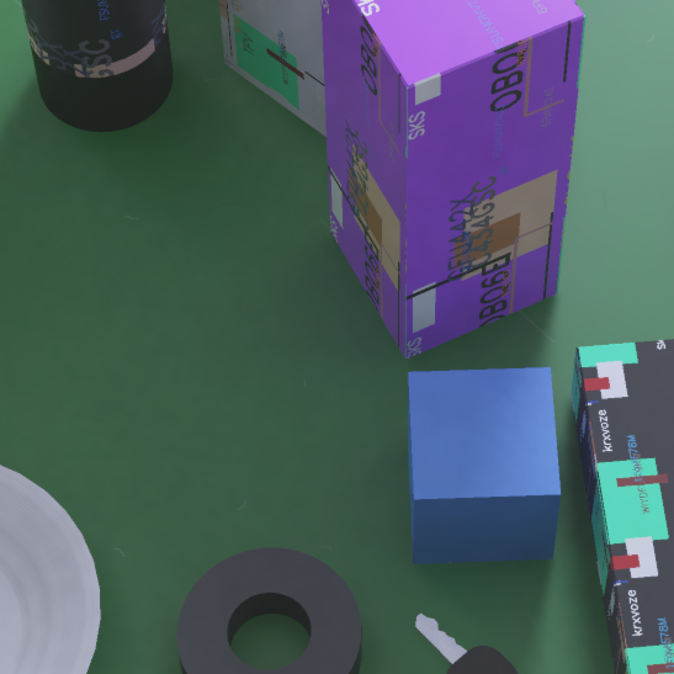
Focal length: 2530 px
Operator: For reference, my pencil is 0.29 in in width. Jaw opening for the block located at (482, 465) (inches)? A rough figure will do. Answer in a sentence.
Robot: I'd say 2 in.
